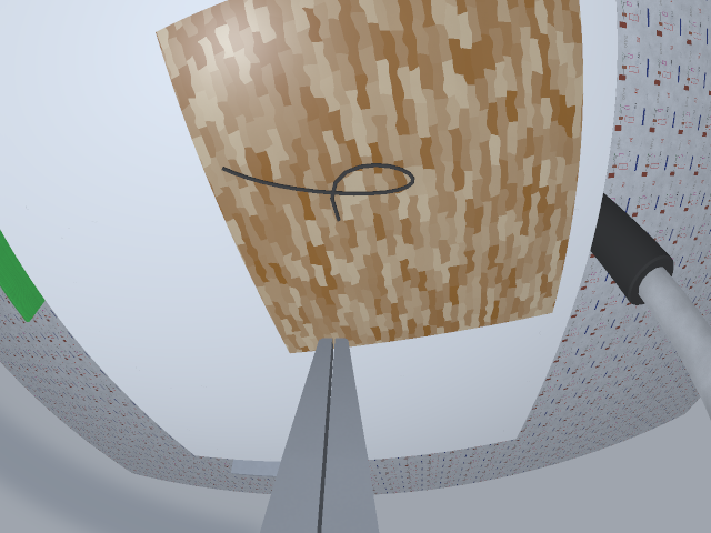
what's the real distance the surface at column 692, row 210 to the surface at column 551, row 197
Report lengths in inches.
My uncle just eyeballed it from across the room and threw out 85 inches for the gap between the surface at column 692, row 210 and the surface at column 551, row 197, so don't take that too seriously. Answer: 78 inches
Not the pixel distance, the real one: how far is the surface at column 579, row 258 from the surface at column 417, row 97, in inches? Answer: 10.7 inches
